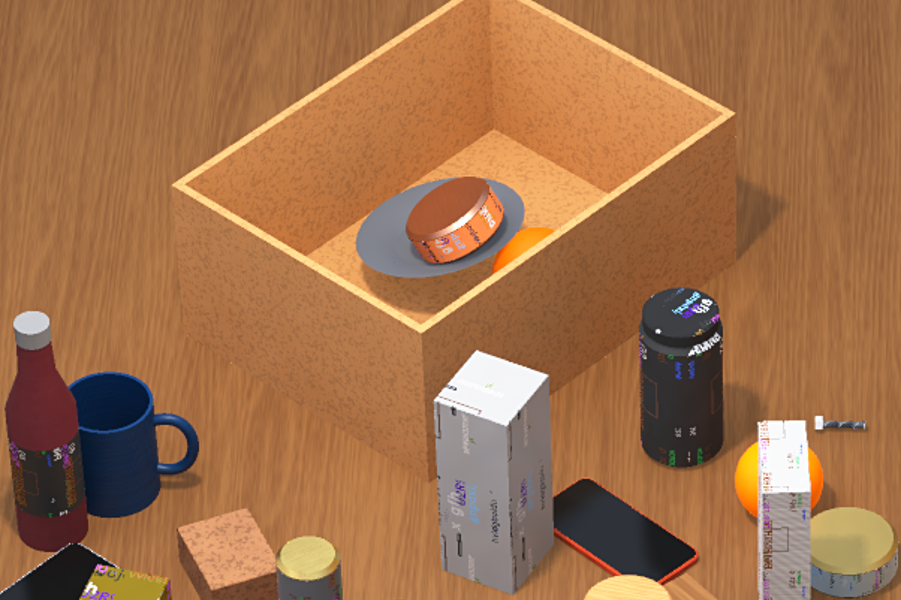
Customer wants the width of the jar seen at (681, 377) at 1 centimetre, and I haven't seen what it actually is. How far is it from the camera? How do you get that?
Actual size ≈ 7.1 cm
Opposite edges: (639, 377), (722, 377)
Size in the image = 722 - 639 = 83 px
Focal length ≈ 6150 px
Depth = focal length × actual size / size in the image = 6150 × 7.1 / 83 = 526.1 cm
